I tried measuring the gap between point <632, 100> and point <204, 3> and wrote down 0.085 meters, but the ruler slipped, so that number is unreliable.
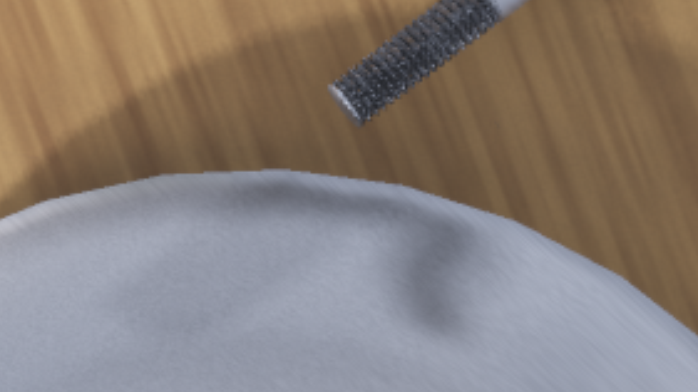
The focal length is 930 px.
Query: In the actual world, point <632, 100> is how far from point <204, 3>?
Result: Close to 0.084 meters.
